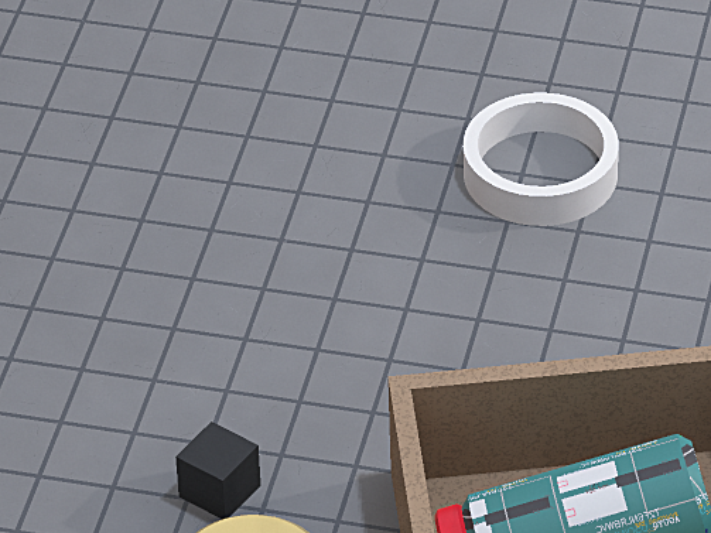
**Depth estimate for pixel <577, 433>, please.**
I'd estimate 2.19 metres.

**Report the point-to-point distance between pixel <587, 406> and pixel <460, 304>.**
Close to 0.16 metres.

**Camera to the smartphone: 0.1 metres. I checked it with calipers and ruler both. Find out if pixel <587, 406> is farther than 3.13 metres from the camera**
Nope

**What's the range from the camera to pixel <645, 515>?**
The depth is 2.06 metres.

